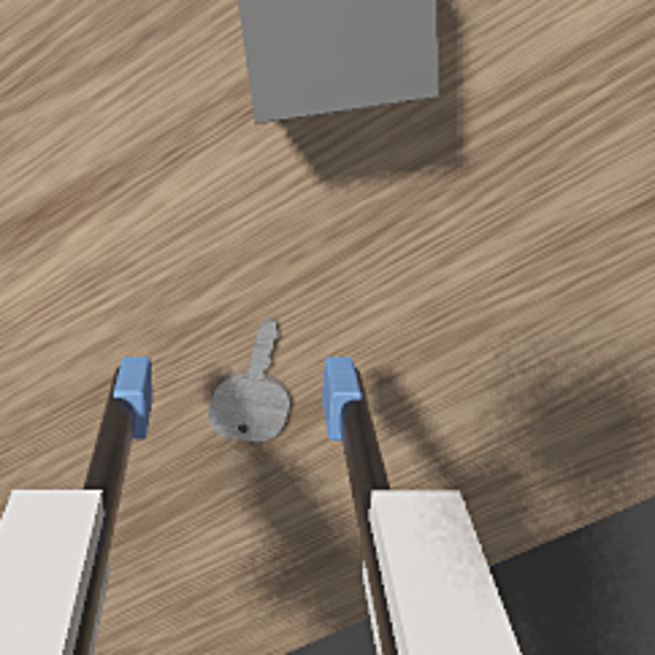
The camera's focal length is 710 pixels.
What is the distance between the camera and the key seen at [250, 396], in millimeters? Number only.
243

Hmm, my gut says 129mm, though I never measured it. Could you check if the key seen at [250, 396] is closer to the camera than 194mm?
nope

